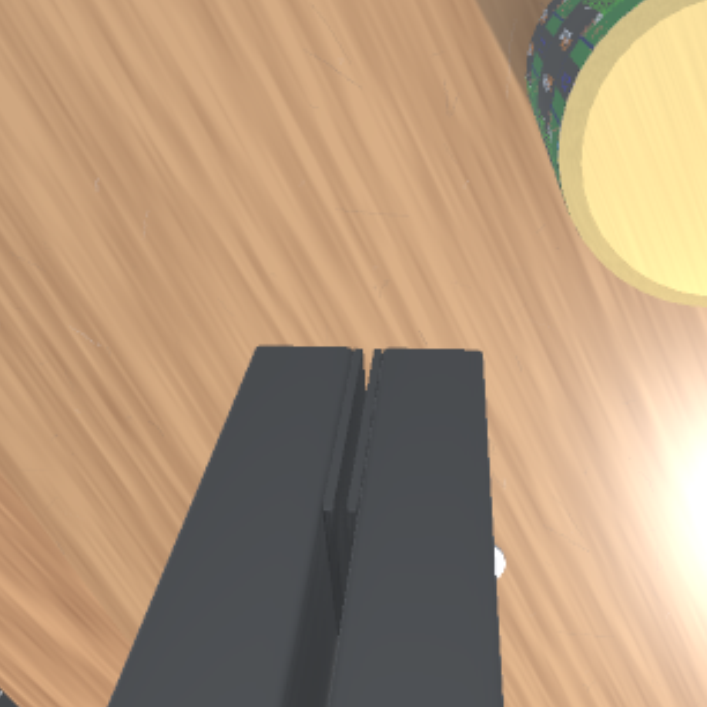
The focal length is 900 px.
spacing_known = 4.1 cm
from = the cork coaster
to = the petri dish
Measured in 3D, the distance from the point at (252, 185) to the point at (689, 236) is 17 cm.
